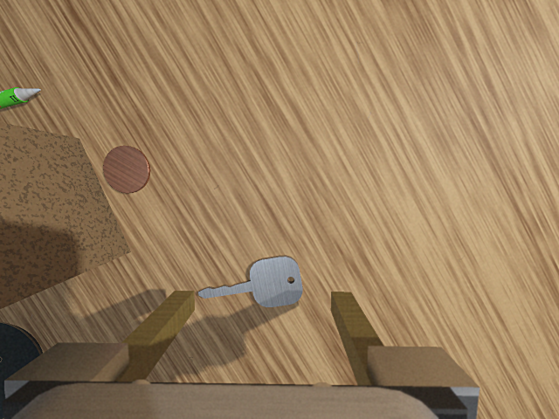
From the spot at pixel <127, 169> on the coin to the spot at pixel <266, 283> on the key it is 9.8 centimeters.
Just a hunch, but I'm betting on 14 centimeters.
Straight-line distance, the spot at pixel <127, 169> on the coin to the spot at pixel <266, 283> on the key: 9.8 centimeters.
